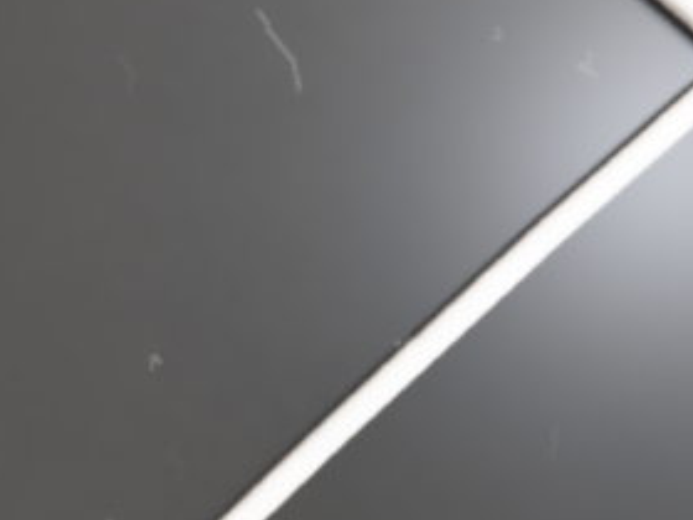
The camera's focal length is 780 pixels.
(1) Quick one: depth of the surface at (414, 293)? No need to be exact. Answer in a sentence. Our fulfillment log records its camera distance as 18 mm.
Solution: About 18 centimeters, going by the photo. Is 18 mm a typo?
